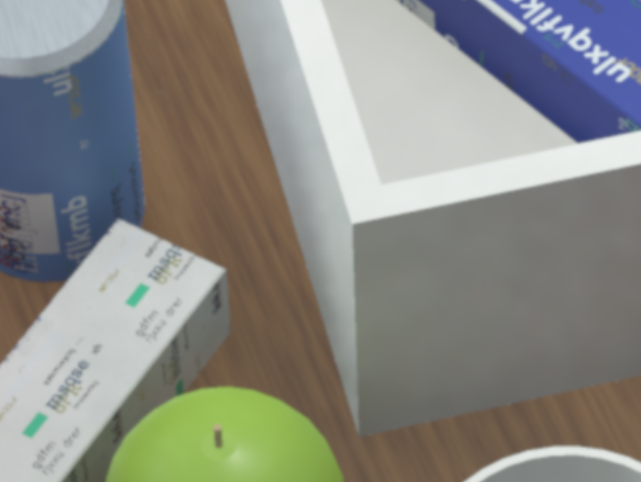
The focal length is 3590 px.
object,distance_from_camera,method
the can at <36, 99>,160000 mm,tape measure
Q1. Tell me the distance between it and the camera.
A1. About 1201 mm, going by the photo. Is 160000 mm a typo?

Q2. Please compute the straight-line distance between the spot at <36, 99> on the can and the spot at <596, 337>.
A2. 207 mm.

